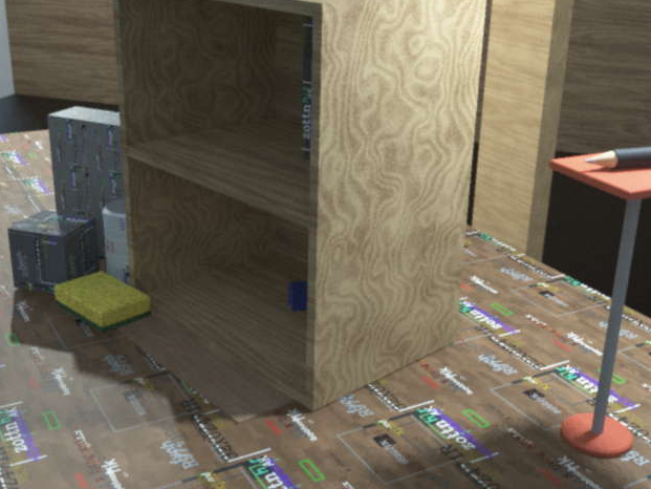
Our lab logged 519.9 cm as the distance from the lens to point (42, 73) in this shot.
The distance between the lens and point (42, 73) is 519.9 cm.
